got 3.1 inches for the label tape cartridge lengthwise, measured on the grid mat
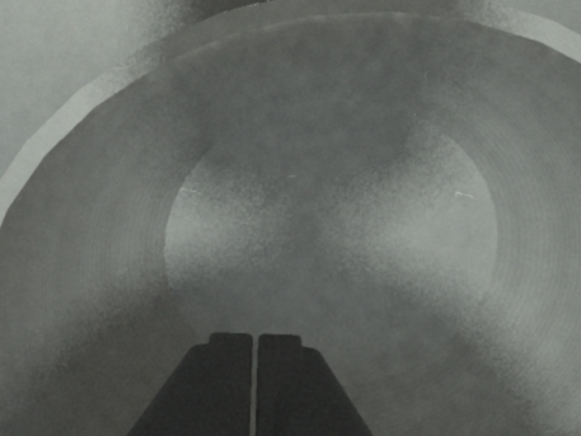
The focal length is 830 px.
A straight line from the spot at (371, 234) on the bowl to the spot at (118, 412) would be 2.3 inches long.
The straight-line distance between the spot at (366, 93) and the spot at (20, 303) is 2.7 inches.
